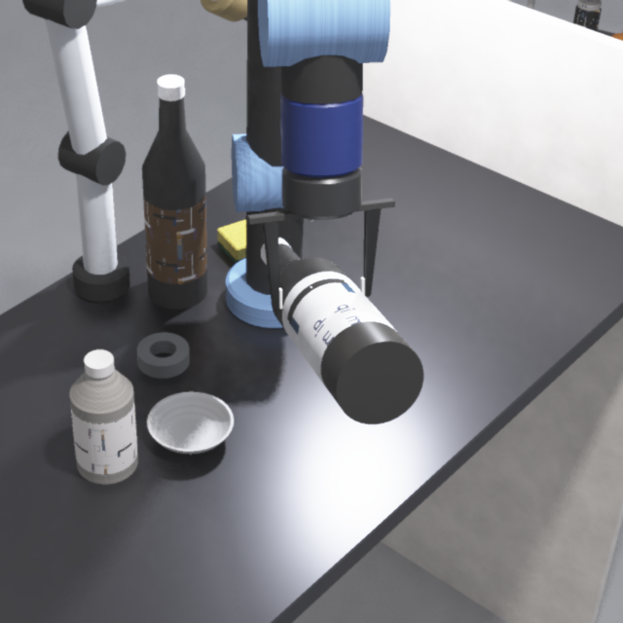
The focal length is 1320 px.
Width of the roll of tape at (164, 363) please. approximately 0.06 m
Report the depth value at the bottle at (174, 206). approximately 1.57 m
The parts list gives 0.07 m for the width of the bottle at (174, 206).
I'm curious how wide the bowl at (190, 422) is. approximately 0.09 m
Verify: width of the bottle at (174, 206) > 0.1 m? no
